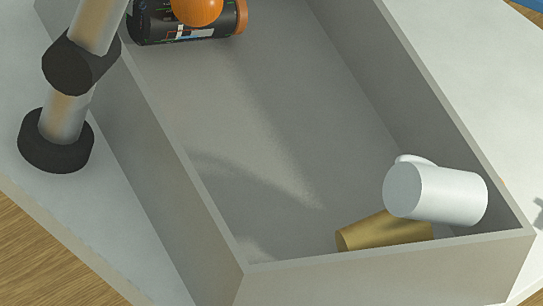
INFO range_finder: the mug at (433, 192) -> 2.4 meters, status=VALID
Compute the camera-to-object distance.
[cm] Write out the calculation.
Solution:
Distance from the camera = 240.0 cm, as given
No estimate is needed, so the answer is 240.0 cm.
